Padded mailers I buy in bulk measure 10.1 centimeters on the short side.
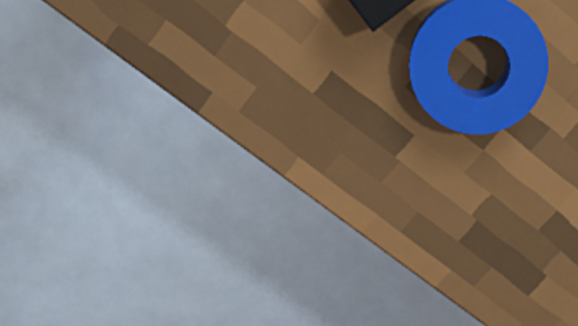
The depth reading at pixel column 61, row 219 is 137.4 centimeters.
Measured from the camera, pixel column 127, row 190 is 133.6 centimeters away.
